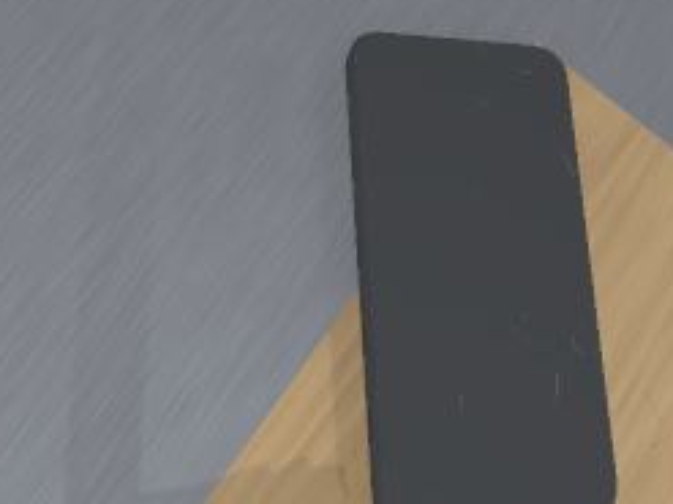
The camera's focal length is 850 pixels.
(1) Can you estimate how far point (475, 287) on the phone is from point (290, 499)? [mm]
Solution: Approximately 81 millimeters
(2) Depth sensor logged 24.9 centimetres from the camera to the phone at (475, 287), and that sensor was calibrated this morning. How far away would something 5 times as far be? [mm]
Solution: 1245 millimeters
